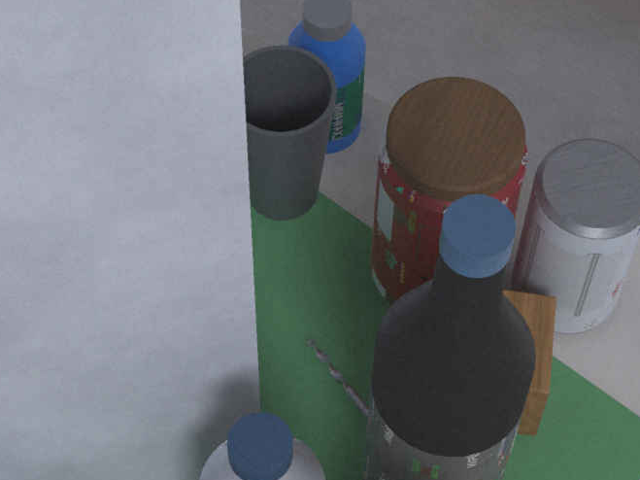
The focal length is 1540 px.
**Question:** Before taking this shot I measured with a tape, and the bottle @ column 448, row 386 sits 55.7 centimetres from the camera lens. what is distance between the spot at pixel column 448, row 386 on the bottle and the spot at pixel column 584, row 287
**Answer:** It comes to 17.5 centimetres.

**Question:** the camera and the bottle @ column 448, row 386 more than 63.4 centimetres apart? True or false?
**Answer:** false

